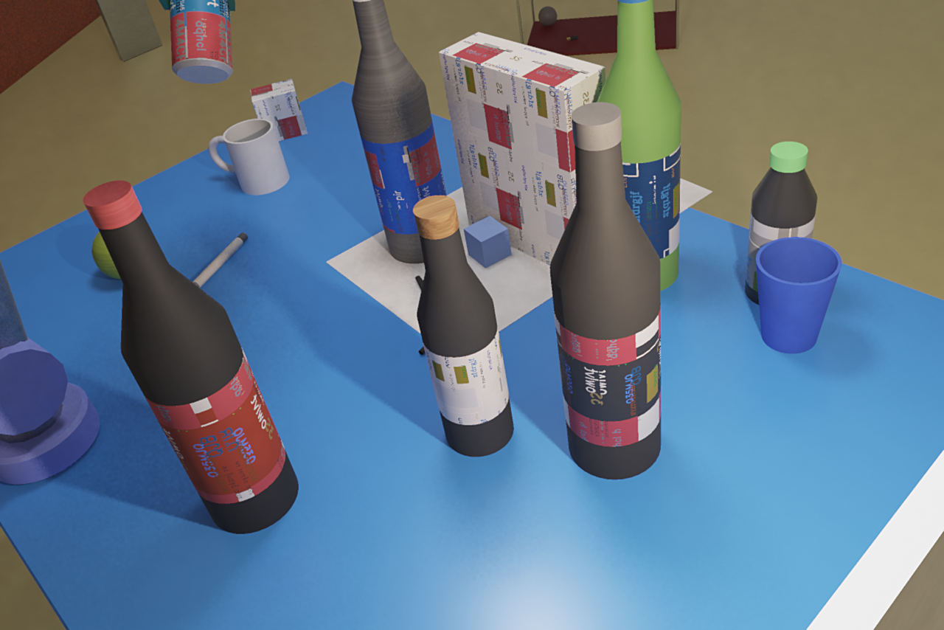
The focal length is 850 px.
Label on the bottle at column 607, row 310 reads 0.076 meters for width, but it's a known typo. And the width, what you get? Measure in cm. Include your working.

Distance from the camera ≈ 58.1 cm
Edges: (552, 291), (660, 291)
Size in pixels = 660 - 552 = 108 px
Physical size = distance from the camera · size in pixels / focal length = 58.1 · 108 / 850 = 7.4 cm
